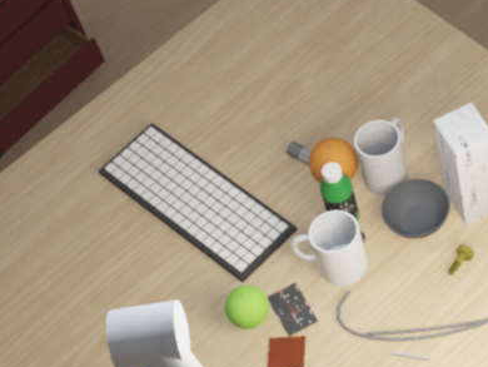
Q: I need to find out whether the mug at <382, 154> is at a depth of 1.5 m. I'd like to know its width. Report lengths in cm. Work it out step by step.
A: Distance from the camera ≈ 234.0 cm
Opposite edges: (358, 159), (403, 156)
Size in pixels = √((403 − 358)² + (159 − 156)²) = 45 px
Focal length ≈ 1460 px
Actual size = distance from the camera × size in pixels / focal length = 234.0 × 45 / 1460 = 7.2 cm
